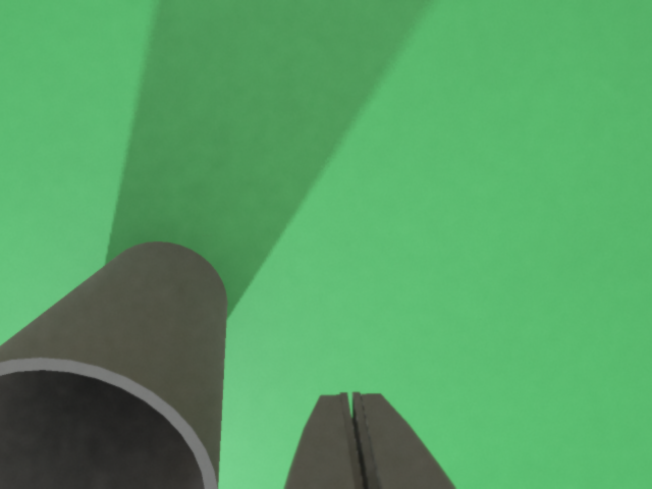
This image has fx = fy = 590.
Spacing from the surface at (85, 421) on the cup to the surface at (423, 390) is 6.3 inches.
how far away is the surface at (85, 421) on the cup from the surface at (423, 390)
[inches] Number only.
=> 6.3
